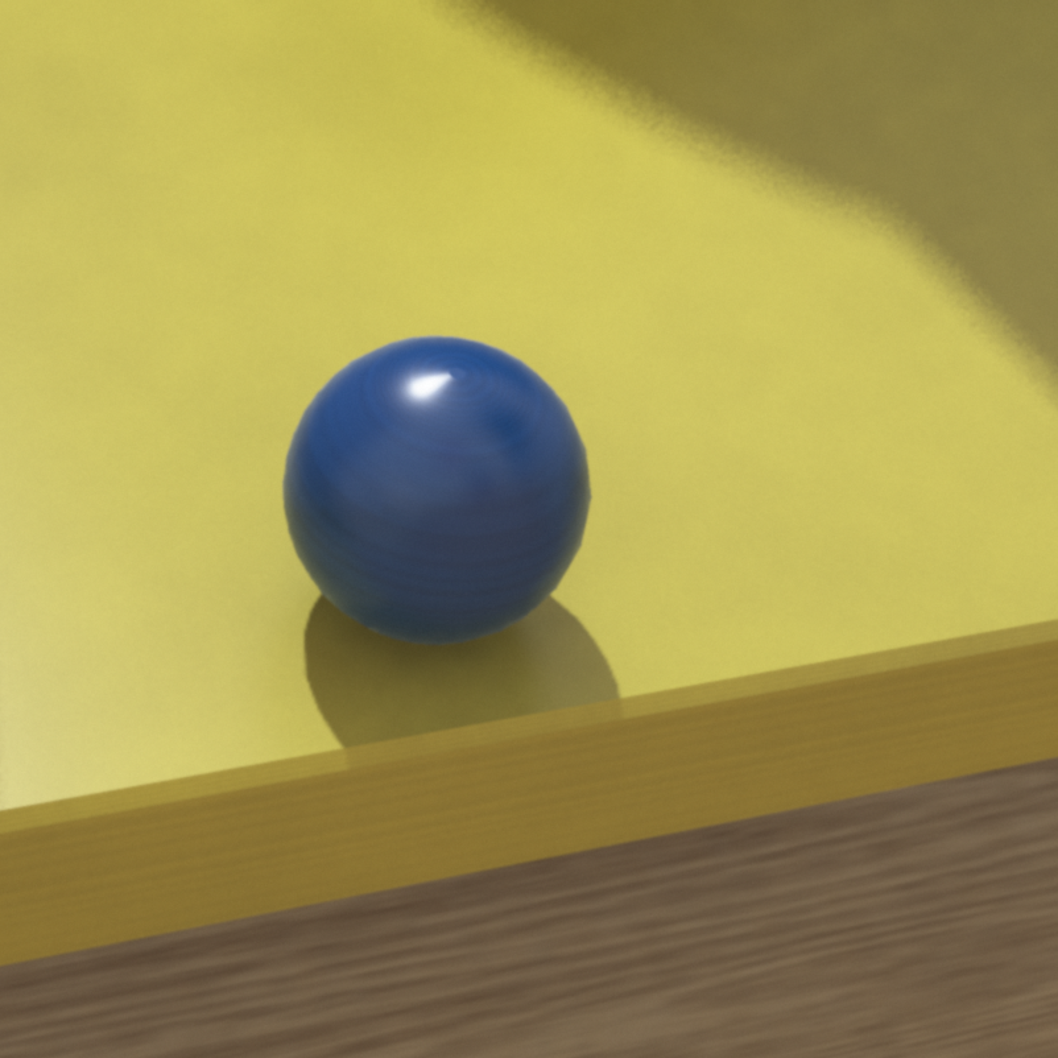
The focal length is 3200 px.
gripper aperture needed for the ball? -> 3.9cm
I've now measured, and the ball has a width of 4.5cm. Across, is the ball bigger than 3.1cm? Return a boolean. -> True
